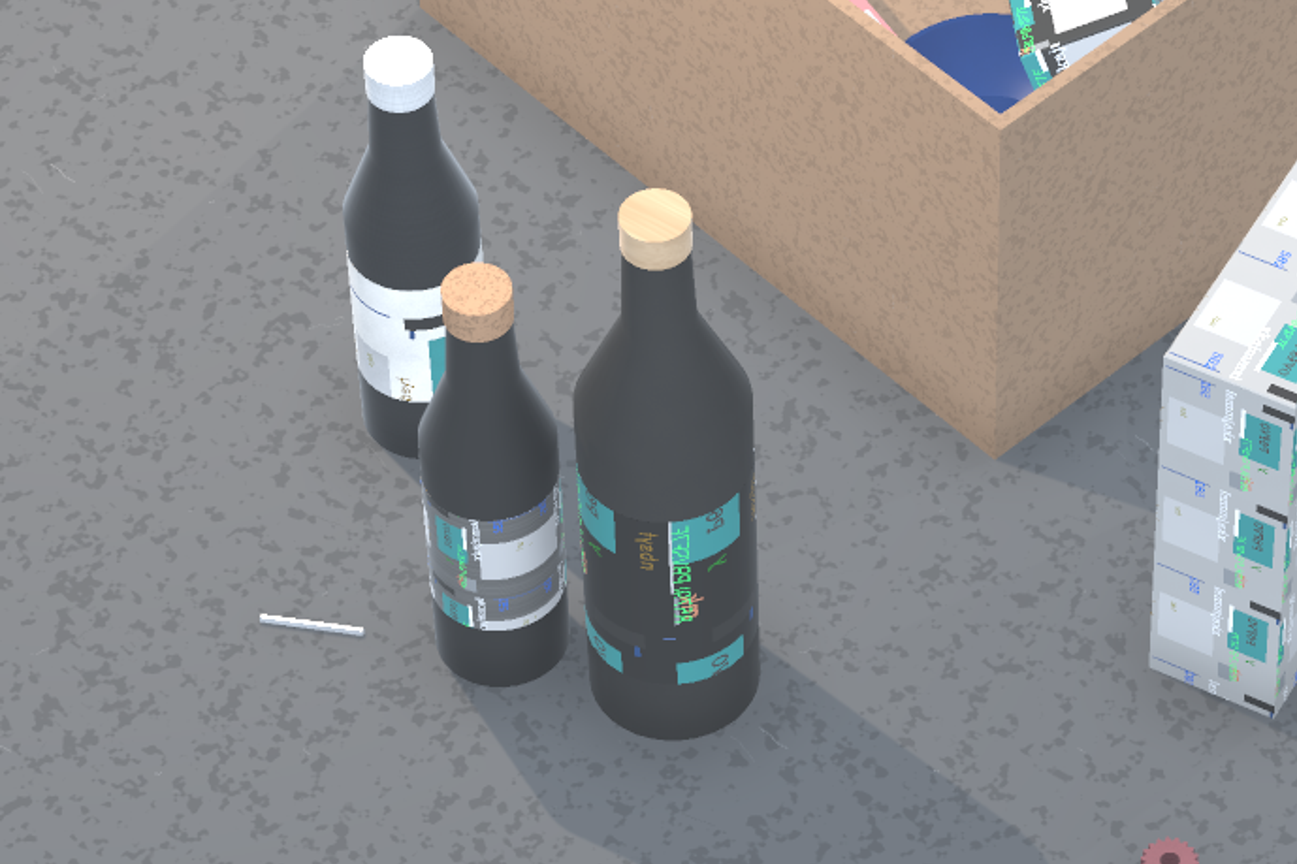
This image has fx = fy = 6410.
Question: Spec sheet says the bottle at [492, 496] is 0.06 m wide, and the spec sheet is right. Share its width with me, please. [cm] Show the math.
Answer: Actual size = 6.0 cm (as stated)
Answer: 6.0 cm
